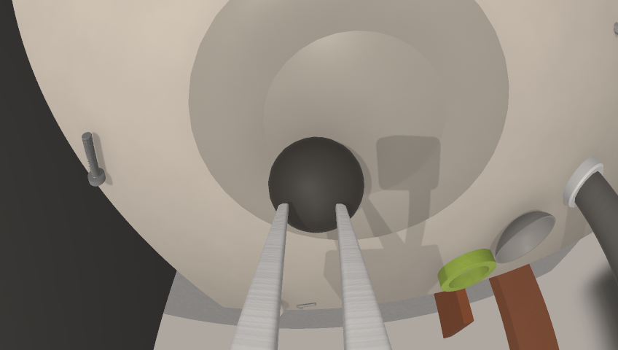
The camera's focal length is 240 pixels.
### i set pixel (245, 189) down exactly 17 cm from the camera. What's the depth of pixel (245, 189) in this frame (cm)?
17 cm.

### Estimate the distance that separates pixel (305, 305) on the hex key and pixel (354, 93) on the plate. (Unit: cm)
34.2 cm.

